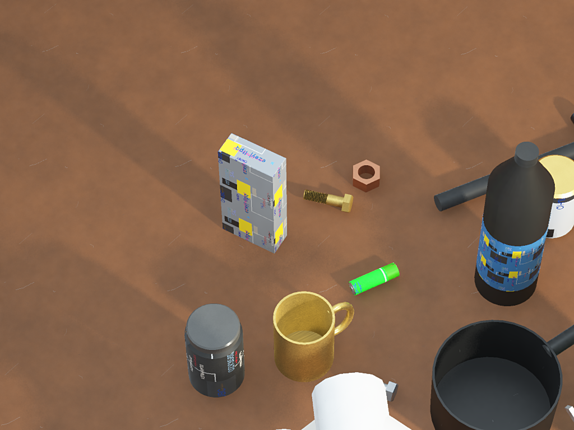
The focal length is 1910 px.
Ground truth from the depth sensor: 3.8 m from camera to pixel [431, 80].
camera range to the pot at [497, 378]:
3.42 m
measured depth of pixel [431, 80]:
3.8 m
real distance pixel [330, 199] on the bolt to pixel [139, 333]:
0.45 m
